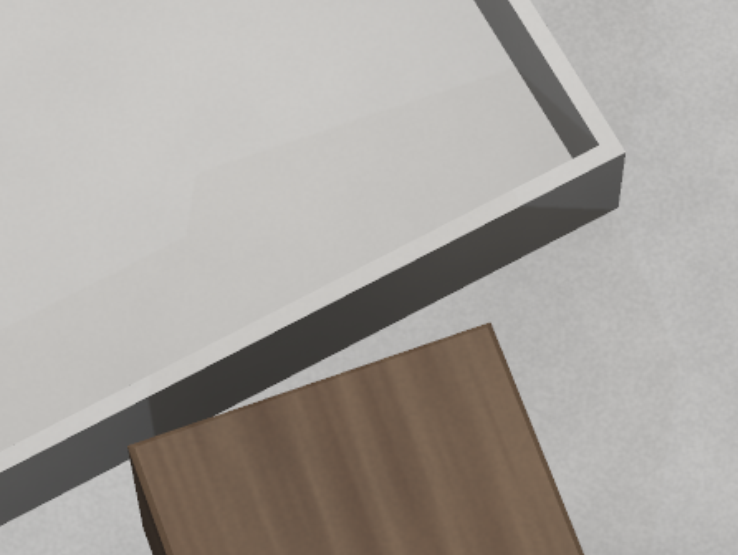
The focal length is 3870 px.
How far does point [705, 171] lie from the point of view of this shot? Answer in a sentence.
In camera coordinates, point [705, 171] has a depth of 57.4 cm.
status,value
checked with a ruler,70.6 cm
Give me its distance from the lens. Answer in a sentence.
Seen from the camera, point [705, 171] lies at a depth of 70.6 cm.
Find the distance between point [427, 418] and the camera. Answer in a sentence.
The range from the camera to point [427, 418] is 64.1 cm.
